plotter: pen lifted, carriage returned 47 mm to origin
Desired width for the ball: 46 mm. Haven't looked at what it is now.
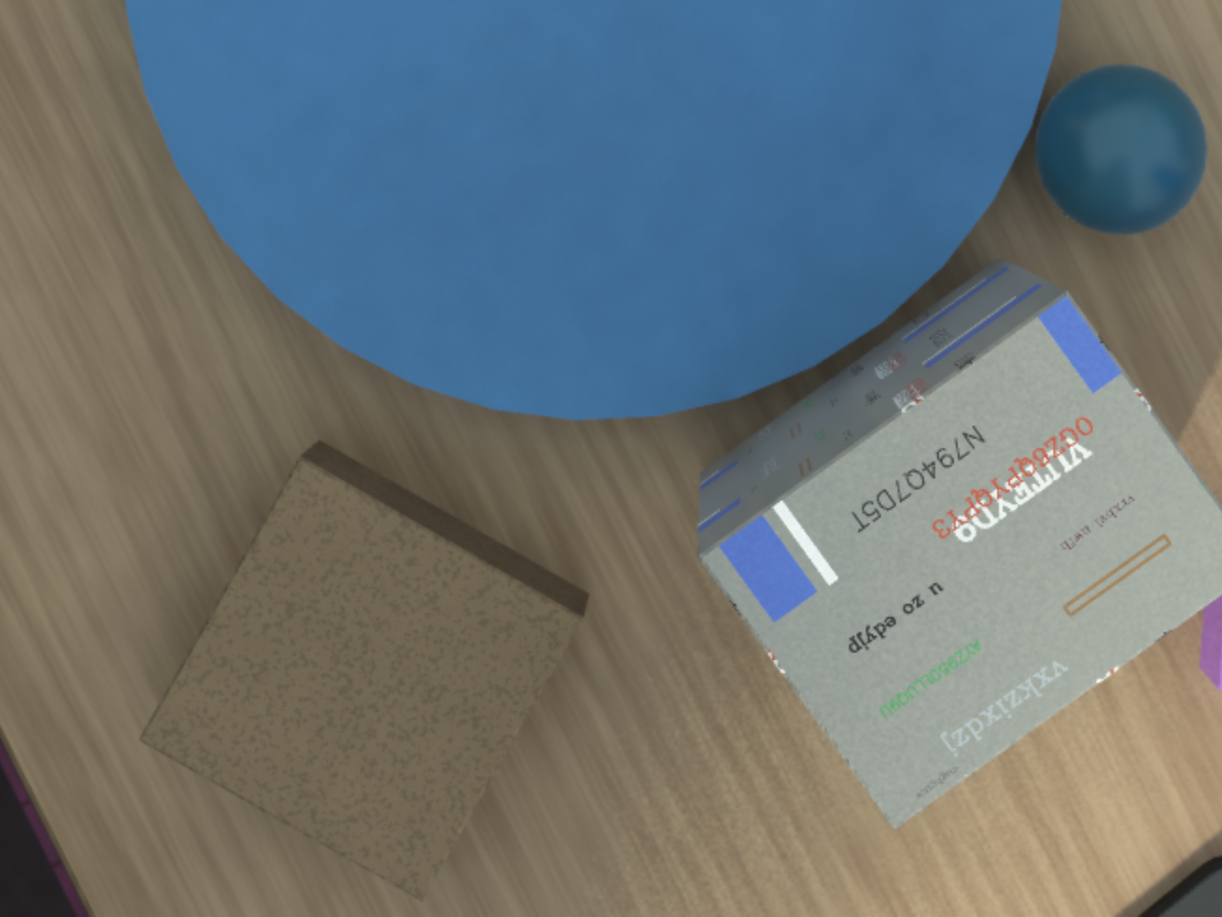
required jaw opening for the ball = 42 mm
